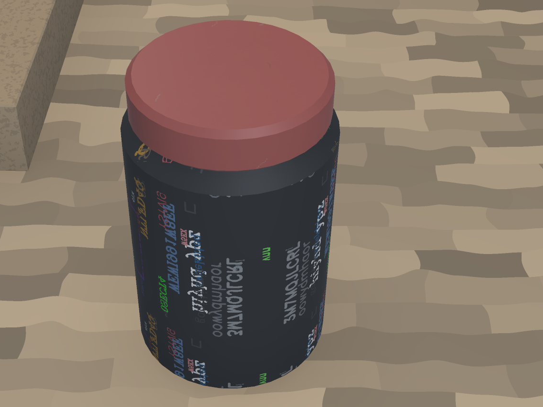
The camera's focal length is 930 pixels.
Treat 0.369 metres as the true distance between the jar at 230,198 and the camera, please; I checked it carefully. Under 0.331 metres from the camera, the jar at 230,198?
No.
